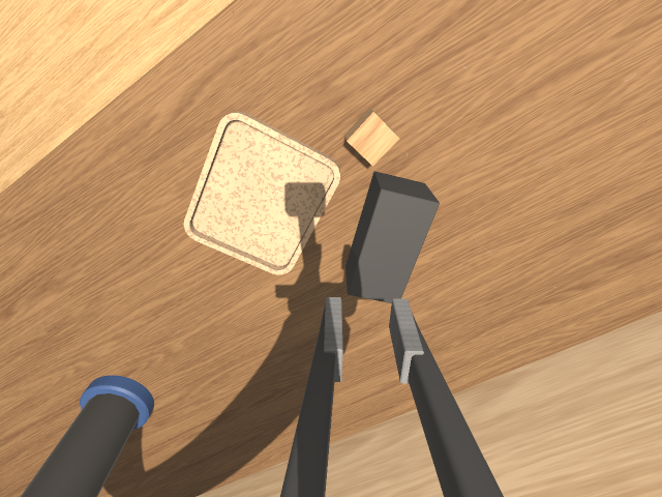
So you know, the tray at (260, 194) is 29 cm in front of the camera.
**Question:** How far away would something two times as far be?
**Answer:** Going by the figure you gave, it's 58 cm.

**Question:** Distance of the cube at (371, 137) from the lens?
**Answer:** Depth: 24.6 cm.

